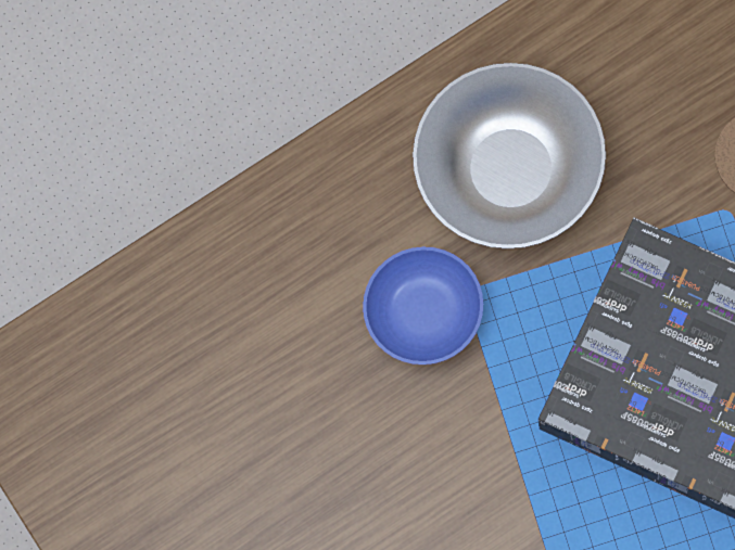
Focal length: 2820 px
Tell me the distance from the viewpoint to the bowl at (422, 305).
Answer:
Maybe 2.59 m.
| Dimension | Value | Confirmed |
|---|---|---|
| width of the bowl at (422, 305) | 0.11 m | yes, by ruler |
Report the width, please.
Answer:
Based on your figure, 0.11 m.
